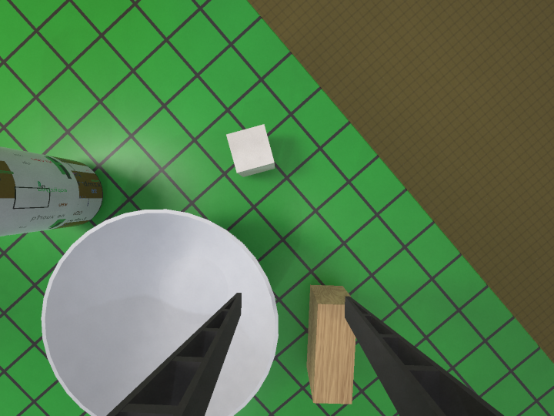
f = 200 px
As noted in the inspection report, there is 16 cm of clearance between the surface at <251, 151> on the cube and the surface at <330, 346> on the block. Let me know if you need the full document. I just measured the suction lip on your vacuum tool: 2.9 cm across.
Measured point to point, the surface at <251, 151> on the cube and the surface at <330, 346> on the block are 16 cm apart.
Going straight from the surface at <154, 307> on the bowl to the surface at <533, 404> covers 37 cm.
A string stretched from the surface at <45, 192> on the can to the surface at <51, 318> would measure 8.3 cm.
